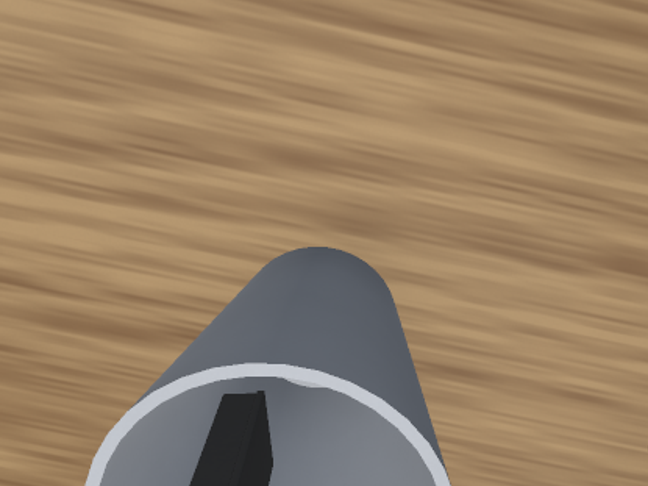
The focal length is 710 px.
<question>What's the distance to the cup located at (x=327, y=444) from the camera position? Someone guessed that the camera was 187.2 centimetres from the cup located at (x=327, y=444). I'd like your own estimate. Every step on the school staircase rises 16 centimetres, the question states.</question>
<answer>24.2 centimetres.</answer>
